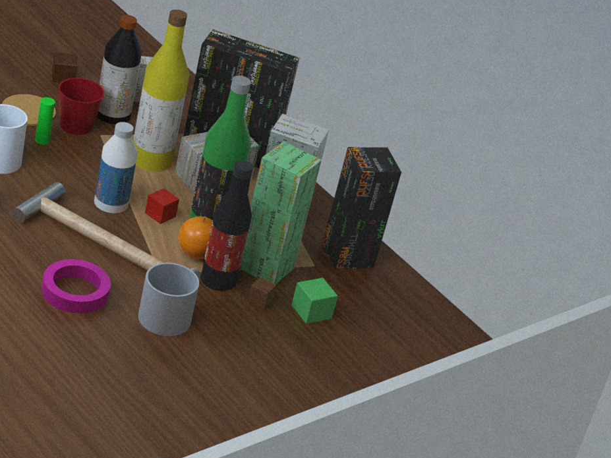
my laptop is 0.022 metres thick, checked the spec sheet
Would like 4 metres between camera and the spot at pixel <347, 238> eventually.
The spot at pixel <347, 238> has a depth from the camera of 2.92 metres.
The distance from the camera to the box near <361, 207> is 2.88 metres.
